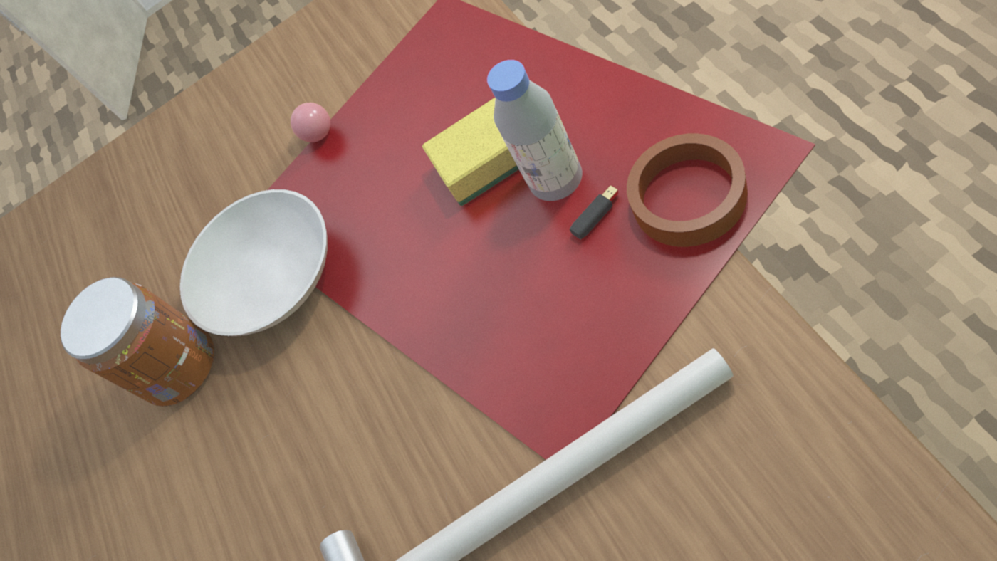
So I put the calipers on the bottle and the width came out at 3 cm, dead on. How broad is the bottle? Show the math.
Actual span ≈ 3.0 cm (your figure)
Answer: 3.0 cm
